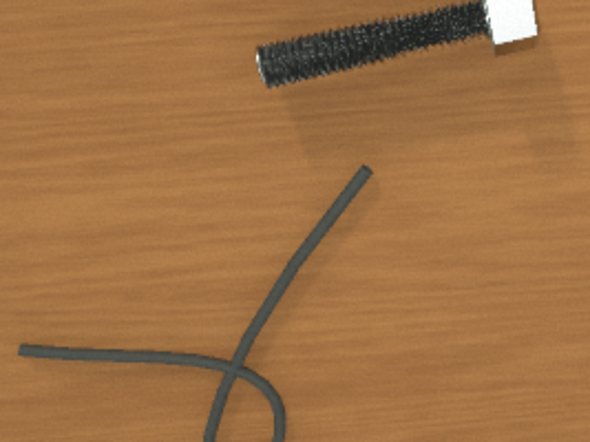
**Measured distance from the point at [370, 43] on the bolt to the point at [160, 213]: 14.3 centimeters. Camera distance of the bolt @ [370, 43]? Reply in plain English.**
The bolt @ [370, 43] sits 34.8 centimeters from the camera.

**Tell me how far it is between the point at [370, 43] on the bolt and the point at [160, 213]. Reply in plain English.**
The segment joining the point at [370, 43] on the bolt and the point at [160, 213] has a length of 14.3 centimeters.

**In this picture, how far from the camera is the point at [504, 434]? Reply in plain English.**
In camera coordinates, the point at [504, 434] has a depth of 45 centimeters.

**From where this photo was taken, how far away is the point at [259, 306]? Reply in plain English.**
The distance from the camera to the point at [259, 306] is 43.4 centimeters.

